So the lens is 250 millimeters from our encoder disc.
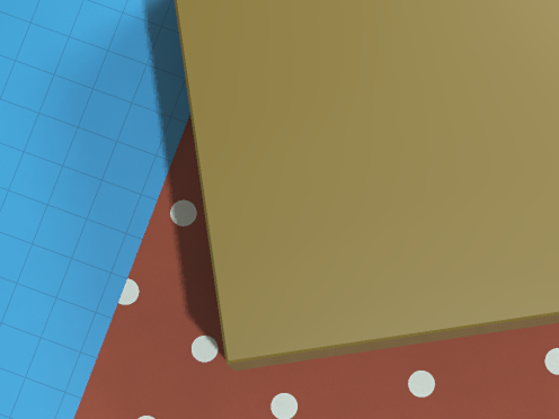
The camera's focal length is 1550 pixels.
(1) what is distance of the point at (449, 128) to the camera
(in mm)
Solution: about 490 millimeters
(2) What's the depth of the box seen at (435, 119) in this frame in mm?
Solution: about 490 millimeters
